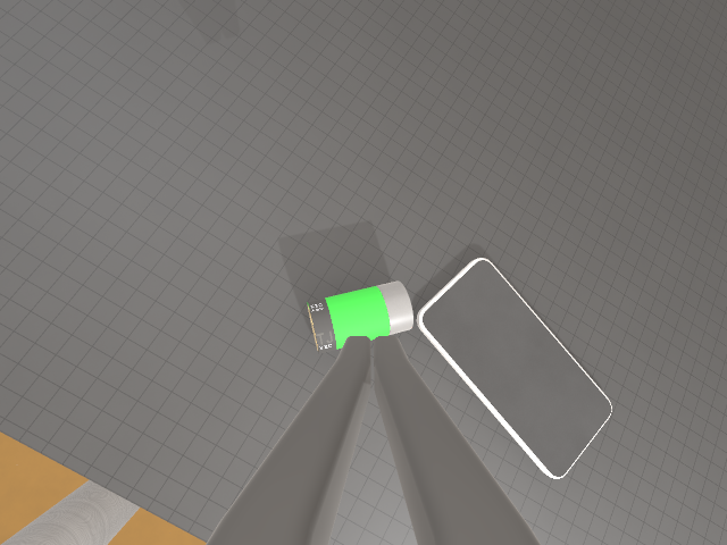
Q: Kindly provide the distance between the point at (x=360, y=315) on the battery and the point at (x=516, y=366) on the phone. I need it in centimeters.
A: about 12.4 cm
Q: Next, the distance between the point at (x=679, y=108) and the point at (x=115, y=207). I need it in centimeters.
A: about 48.2 cm
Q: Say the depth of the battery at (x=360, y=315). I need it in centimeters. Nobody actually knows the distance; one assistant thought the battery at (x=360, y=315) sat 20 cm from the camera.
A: about 19.7 cm
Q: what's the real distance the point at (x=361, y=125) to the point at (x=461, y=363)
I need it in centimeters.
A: about 18.9 cm
